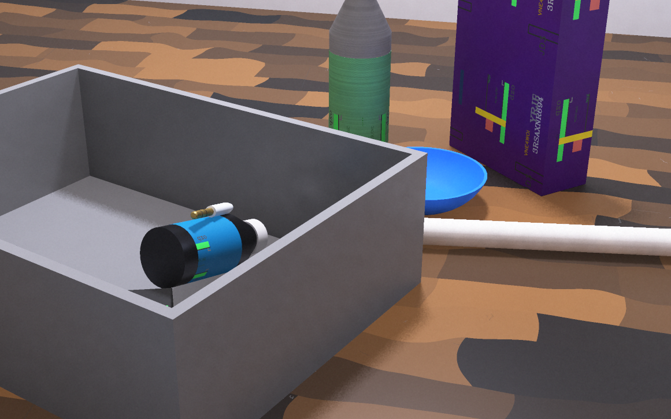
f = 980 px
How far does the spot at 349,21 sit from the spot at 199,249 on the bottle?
Approximately 34.7 cm.
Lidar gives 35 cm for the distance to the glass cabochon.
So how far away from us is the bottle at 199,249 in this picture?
Approximately 77.4 cm.
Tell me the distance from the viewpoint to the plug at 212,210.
Approximately 80.3 cm.
